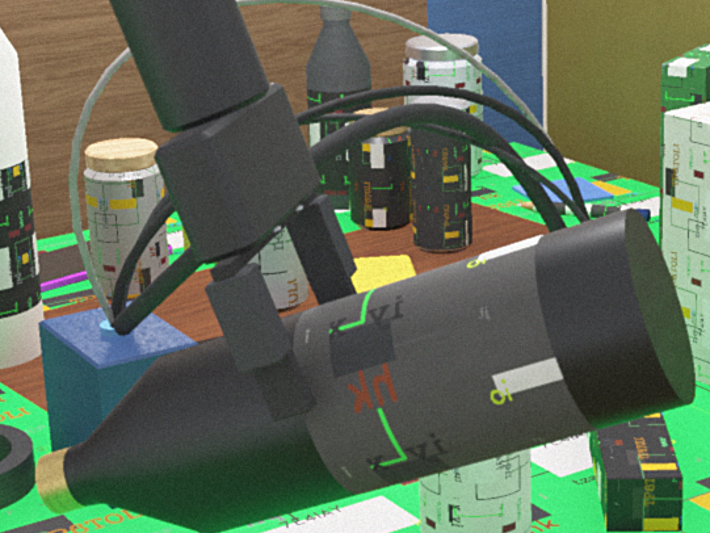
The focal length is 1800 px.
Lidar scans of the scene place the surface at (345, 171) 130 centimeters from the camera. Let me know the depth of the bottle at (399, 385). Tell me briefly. The camera is 57.6 centimeters from the bottle at (399, 385).
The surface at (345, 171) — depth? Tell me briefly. It's 130 centimeters, as stated.
